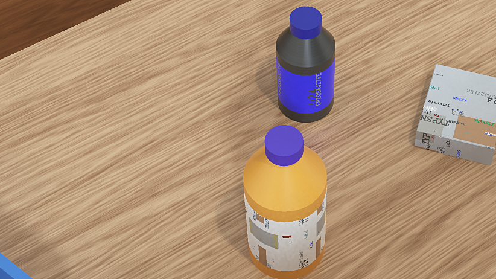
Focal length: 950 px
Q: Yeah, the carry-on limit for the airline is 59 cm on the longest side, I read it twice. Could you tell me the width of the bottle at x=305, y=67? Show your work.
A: Depth ~ 89.3 cm
Edge pixels: (276, 64), (334, 64)
Size in pixels = 334 - 276 = 58 px
Physical size = depth * size in pixels / focal length = 89.3 * 58 / 950 = 5.5 cm
